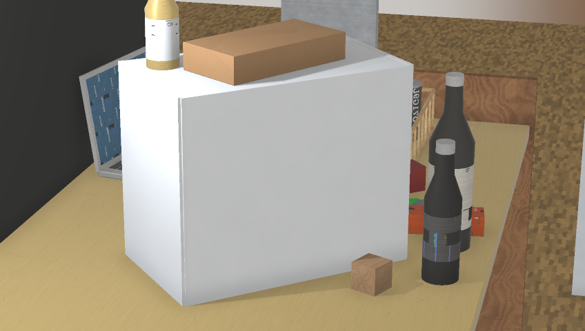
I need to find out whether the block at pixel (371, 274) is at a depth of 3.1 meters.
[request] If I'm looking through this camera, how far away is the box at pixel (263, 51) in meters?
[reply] 2.15
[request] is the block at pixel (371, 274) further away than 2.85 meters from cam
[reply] nope
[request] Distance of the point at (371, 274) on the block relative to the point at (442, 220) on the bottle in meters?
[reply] 0.14
